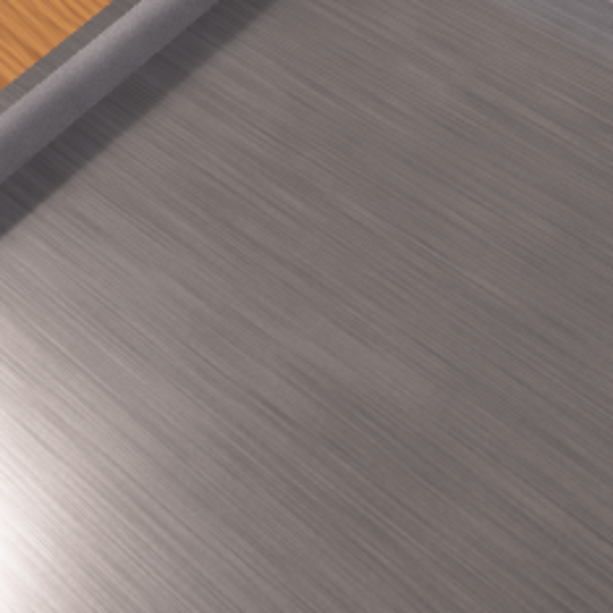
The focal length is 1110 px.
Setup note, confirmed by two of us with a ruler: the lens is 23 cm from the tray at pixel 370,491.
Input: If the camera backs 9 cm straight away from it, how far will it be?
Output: 32 cm
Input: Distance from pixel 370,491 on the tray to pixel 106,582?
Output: 5.7 cm
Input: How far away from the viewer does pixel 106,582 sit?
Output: 22.7 cm
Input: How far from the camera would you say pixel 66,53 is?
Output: 28.1 cm
